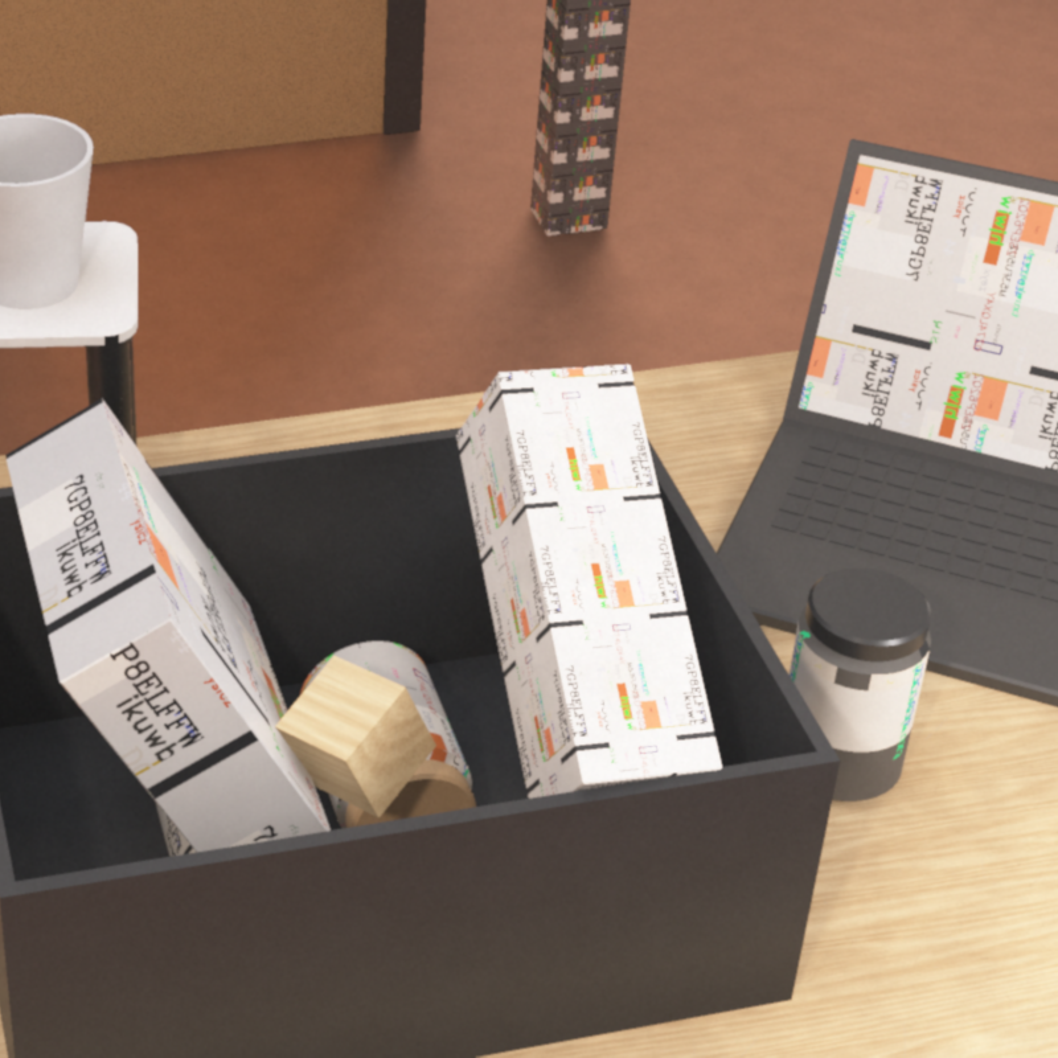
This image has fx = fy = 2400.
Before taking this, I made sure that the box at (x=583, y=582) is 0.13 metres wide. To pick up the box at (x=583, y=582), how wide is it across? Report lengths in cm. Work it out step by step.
Real size = 13.0 cm (your figure)
So the width is 13.0 cm.
